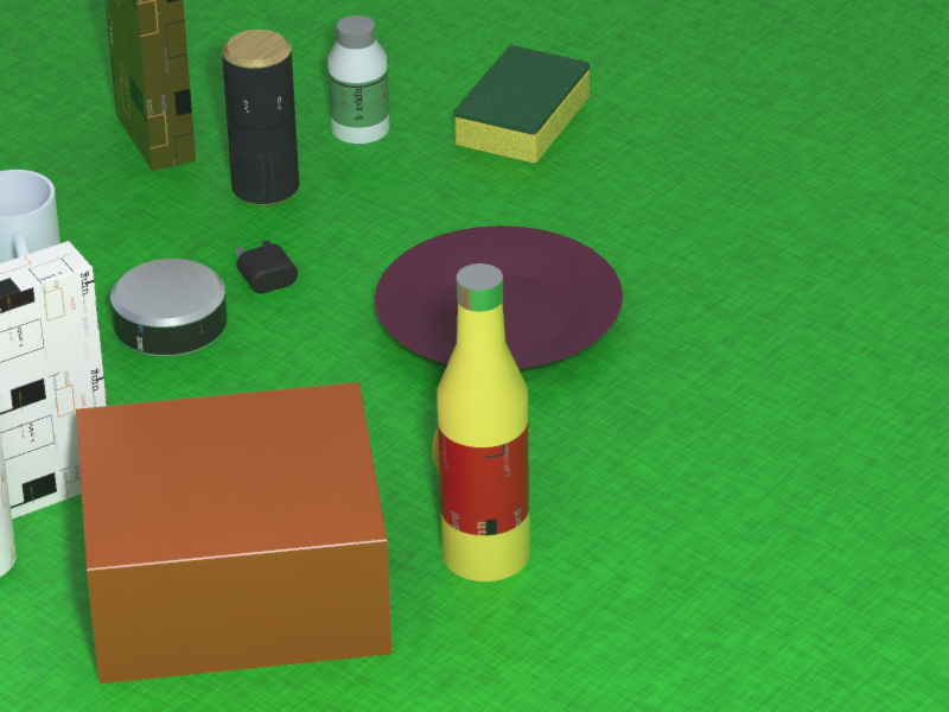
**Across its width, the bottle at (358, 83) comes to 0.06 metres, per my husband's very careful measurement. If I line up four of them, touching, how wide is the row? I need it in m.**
0.24 metres.

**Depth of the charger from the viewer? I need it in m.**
About 3.46 metres.

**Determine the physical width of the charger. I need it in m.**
About 0.05 metres.

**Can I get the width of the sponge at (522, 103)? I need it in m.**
About 0.1 metres.

